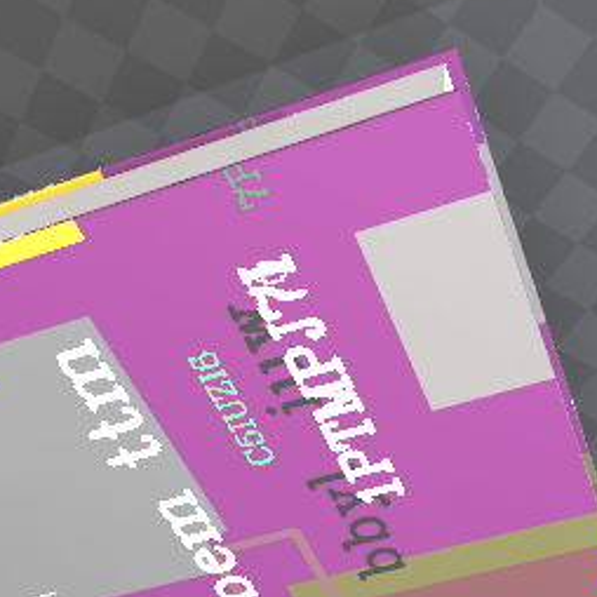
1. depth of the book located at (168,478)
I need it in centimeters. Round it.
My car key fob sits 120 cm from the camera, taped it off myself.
17
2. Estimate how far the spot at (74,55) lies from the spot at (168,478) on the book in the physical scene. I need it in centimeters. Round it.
7
